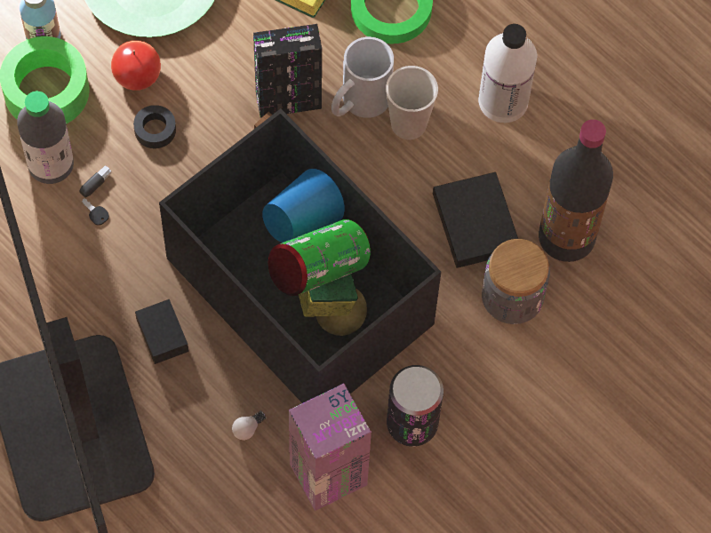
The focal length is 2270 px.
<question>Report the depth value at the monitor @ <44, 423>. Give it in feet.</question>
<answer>9.4 ft</answer>
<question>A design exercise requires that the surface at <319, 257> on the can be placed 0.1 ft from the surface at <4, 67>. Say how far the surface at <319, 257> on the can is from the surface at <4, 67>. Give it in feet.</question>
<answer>1.9 ft</answer>
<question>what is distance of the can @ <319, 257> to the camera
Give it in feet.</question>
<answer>9 ft</answer>
